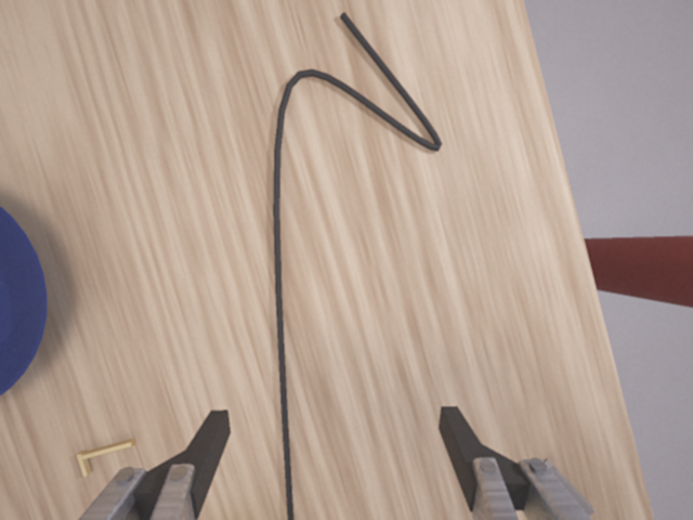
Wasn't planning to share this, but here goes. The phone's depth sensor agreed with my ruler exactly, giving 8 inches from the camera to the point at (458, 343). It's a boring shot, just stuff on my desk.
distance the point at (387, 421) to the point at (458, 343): 3 inches
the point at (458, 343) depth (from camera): 8 inches
